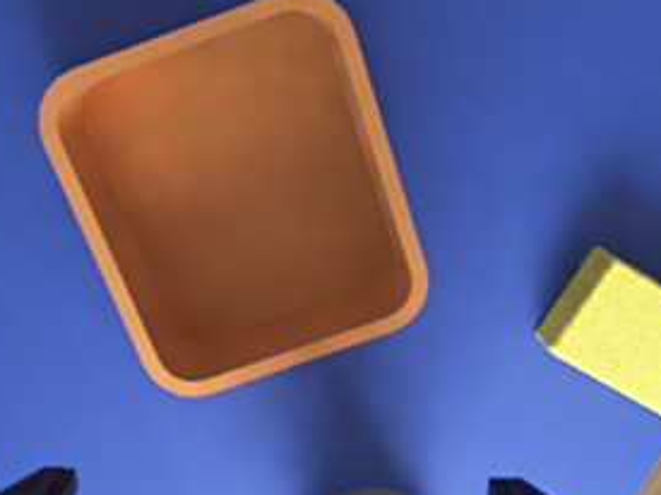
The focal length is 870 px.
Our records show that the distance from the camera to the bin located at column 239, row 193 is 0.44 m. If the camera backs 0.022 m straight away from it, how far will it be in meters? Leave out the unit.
0.462
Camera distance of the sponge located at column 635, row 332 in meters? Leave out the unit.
0.443
